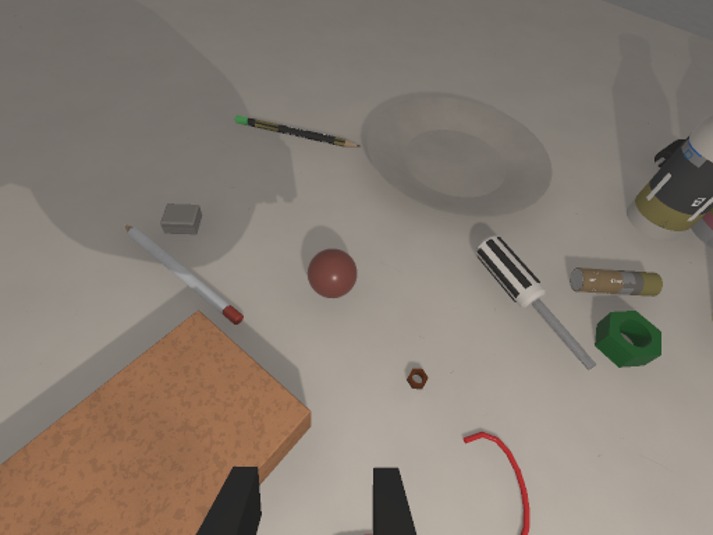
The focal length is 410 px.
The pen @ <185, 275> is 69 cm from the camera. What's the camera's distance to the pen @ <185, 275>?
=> 69 cm
